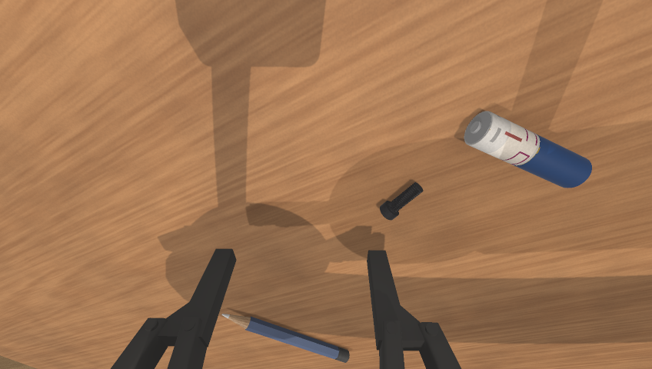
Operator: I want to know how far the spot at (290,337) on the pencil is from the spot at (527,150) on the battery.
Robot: 22.1 cm
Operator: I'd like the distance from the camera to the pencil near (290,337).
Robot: 23.4 cm
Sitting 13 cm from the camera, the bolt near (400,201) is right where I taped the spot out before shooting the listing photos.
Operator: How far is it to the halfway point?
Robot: 6.5 cm
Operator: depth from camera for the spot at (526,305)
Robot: 18.9 cm
